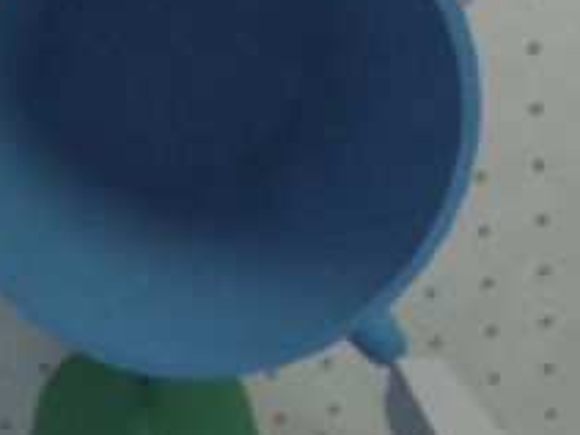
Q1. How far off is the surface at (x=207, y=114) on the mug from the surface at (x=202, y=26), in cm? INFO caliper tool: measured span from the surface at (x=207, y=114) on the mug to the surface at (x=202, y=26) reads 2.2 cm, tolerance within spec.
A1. 2.2 cm.

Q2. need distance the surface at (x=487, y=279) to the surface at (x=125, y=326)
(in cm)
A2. 13.1 cm.

